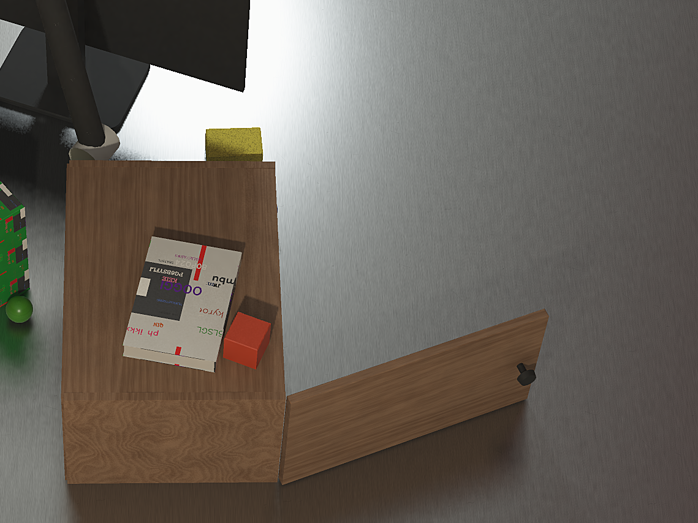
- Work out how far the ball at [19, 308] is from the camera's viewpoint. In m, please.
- roughly 3.27 metres
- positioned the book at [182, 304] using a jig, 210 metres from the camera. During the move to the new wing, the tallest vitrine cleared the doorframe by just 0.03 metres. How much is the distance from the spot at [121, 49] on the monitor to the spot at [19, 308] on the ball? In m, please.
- roughly 0.47 metres
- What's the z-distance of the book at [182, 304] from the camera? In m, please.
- About 3.05 metres, going by the photo. Is 210 metres a typo?
